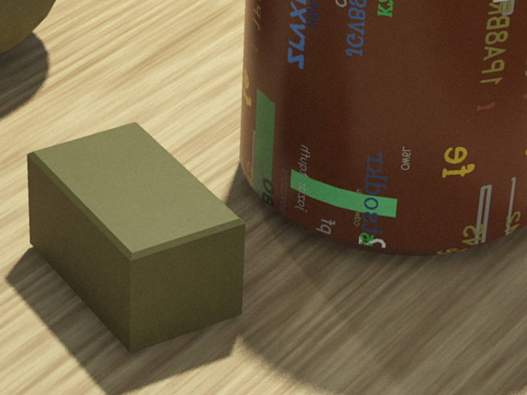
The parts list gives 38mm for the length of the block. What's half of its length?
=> 19mm
